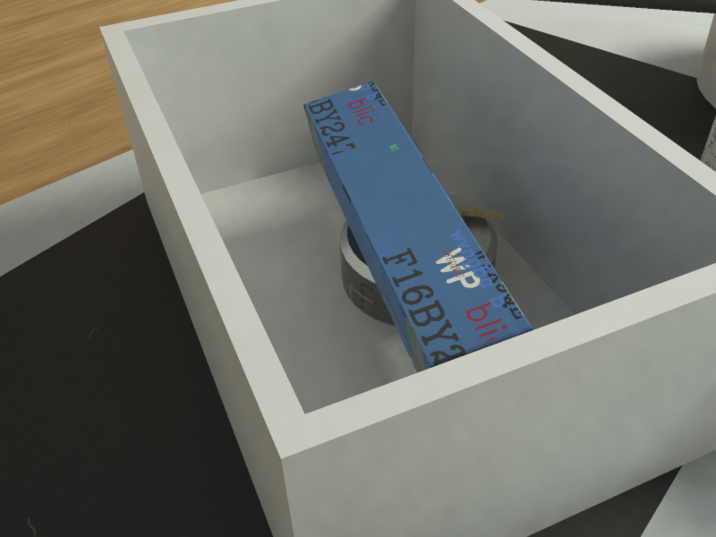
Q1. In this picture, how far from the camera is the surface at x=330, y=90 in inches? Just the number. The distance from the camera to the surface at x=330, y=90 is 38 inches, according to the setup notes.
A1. 38

